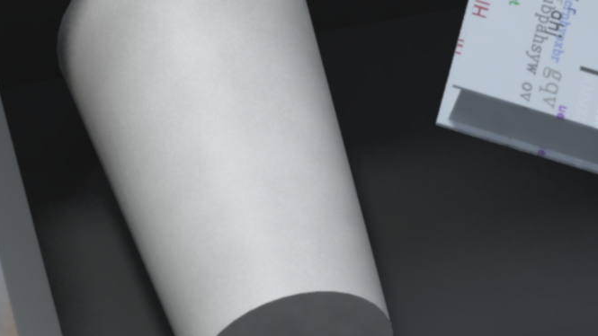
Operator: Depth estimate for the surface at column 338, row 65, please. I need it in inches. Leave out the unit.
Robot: 25.1
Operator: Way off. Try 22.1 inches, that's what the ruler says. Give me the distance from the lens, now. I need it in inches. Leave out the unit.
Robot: 22.1
